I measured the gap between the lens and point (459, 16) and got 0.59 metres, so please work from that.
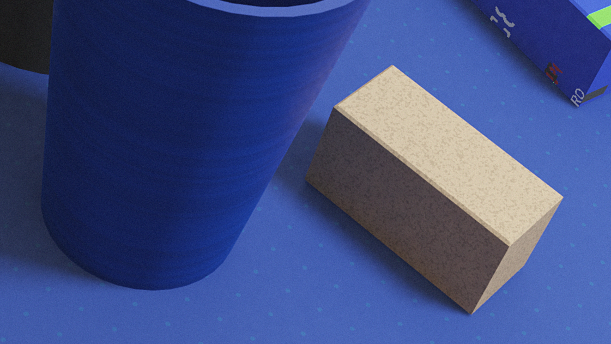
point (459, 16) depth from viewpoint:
0.59 metres.
